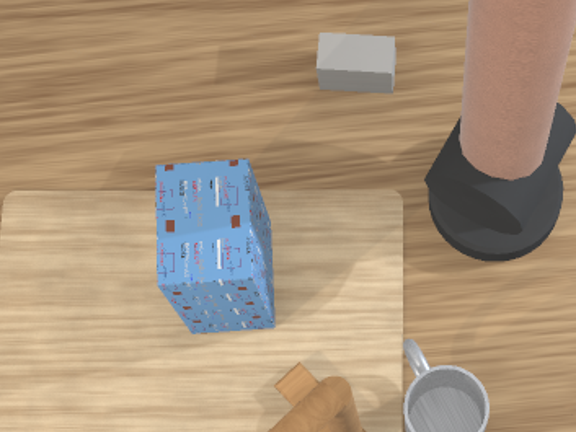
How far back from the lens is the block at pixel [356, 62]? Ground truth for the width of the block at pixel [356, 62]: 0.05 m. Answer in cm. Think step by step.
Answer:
Actual span = 5.0 cm (from the question)
Edge pixels: (317, 60), (393, 65)
Span in the image = √((393 − 317)² + (65 − 60)²) = 76 px
Focal length ≈ 1450 px
Depth = focal length × actual span ÷ span in the image = 1450 × 5.0 ÷ 76 = 95.4 cm
